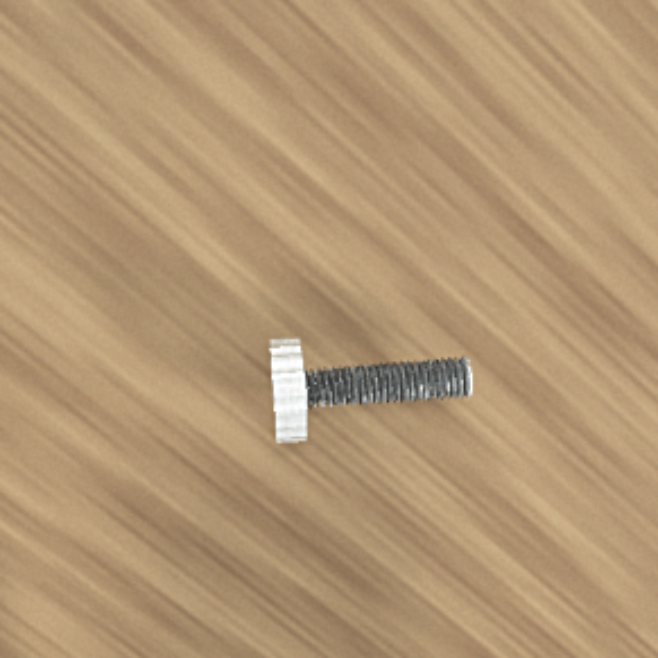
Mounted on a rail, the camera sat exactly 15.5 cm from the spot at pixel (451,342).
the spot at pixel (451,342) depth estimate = 15.5 cm
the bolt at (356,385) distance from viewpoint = 14.5 cm
